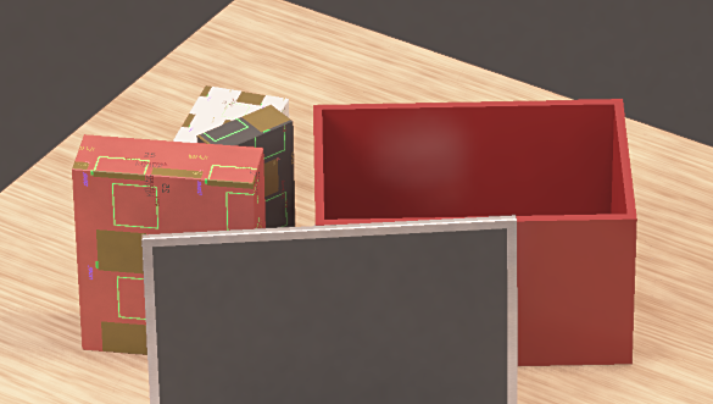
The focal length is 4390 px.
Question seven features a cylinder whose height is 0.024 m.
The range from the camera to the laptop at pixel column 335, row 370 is 4.07 m.
